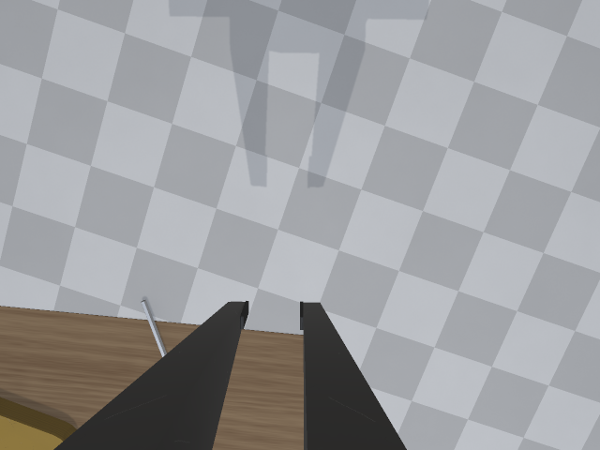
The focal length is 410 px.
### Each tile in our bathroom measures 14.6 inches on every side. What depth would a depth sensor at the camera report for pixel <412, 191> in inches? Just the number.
8.5

